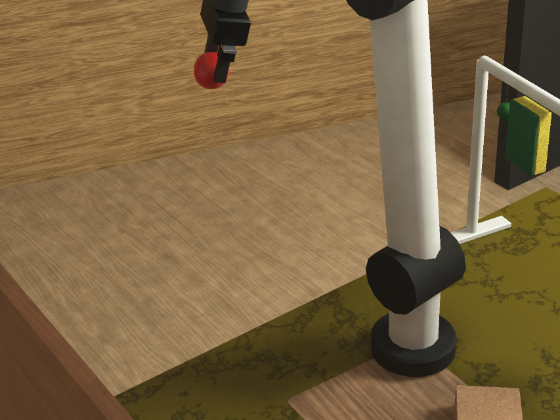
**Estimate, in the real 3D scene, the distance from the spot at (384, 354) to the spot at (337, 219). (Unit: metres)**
approx. 1.77 metres

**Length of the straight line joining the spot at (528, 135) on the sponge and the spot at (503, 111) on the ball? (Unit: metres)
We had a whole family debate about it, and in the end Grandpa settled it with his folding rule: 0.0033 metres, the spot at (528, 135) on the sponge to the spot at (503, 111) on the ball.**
0.0033 metres can't be right. It looks like about 0.09 metres.

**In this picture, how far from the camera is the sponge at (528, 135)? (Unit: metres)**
approx. 1.62 metres

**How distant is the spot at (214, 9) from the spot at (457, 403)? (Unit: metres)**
approx. 0.74 metres

